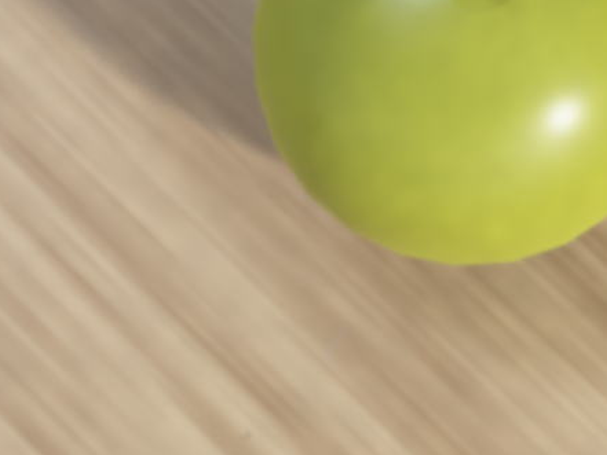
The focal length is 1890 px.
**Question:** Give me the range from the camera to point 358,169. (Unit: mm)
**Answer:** 277

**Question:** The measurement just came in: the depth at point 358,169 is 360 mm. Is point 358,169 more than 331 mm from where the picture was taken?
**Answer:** Yes

